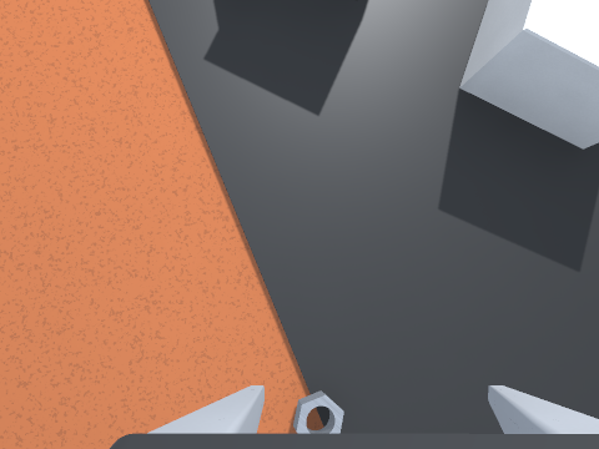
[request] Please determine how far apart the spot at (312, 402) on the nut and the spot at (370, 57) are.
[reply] 146 millimetres
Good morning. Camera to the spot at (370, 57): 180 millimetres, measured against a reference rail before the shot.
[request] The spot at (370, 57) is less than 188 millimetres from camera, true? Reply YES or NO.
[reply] YES
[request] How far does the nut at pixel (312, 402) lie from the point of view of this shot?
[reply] 147 millimetres
